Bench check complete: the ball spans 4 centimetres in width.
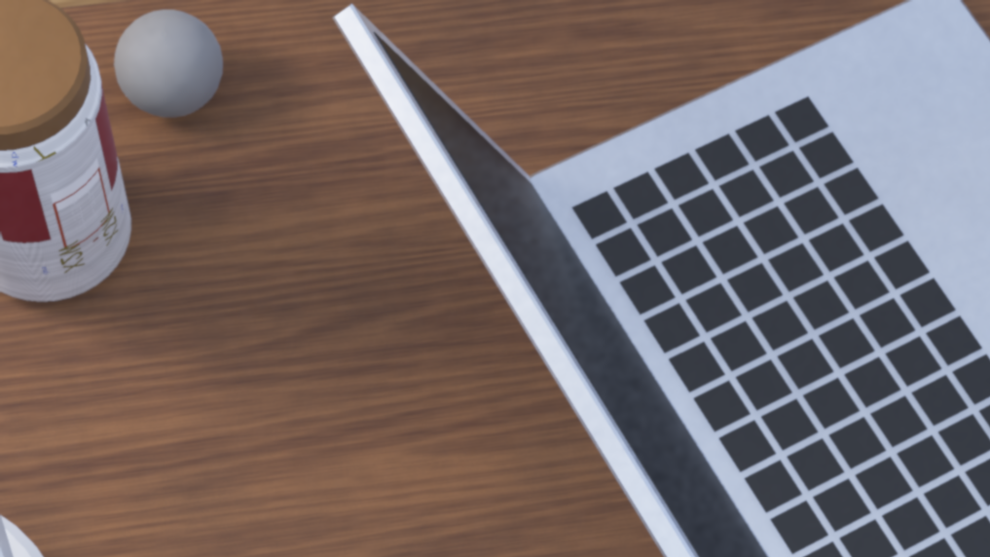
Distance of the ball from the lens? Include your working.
True size ≈ 4.0 cm, as given
Endpoints: (130, 25), (206, 101)
Apparent size = √((206 - 130)² + (101 - 25)²) = 107 px
Focal length ≈ 2590 px
Depth = focal length · true size / apparent size = 2590 · 4.0 / 107 = 96.8 cm
